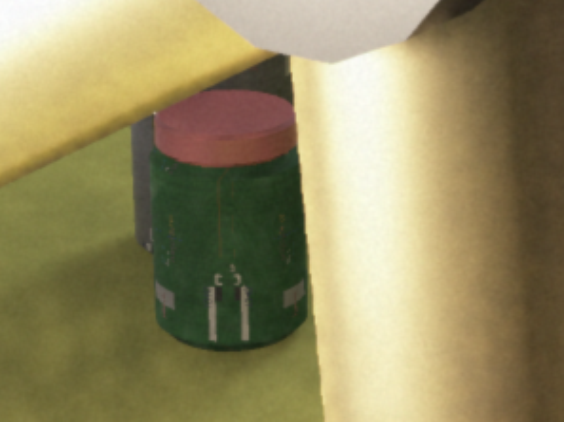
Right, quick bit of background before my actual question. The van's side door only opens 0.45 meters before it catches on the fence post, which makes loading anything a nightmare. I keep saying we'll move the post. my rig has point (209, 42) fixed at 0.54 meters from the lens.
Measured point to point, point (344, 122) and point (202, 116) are 0.438 meters apart.
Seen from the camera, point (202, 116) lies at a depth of 0.971 meters.
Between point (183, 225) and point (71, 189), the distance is 0.169 meters.
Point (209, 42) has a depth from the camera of 0.54 meters.
